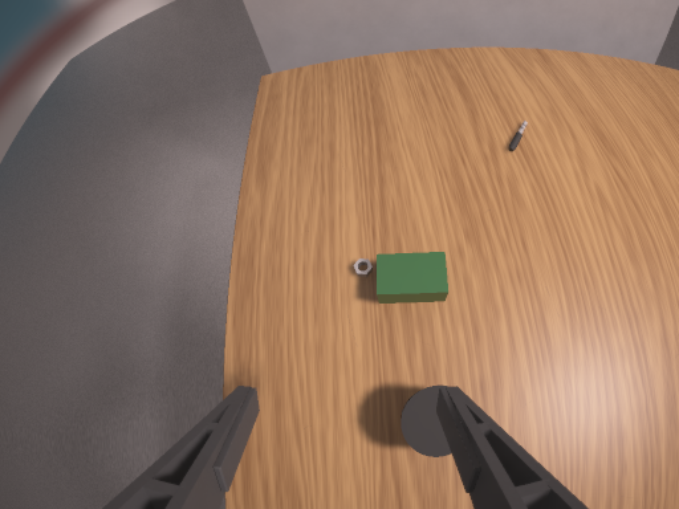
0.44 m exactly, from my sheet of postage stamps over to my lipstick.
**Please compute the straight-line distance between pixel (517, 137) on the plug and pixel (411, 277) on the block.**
Roughly 0.239 m

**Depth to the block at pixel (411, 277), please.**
Roughly 0.289 m

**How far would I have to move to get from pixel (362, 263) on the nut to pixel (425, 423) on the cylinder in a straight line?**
Roughly 0.165 m

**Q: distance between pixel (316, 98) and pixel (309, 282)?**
Roughly 0.288 m

